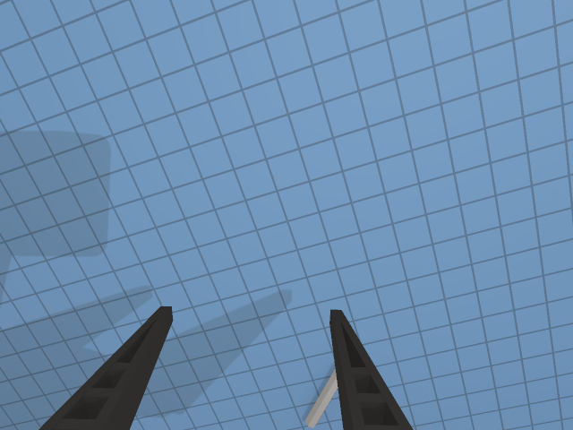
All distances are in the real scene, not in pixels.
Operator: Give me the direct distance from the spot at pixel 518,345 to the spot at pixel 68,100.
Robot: 18 cm.
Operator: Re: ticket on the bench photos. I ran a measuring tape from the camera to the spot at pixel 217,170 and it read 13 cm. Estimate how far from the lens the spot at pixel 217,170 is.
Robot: 13 cm.
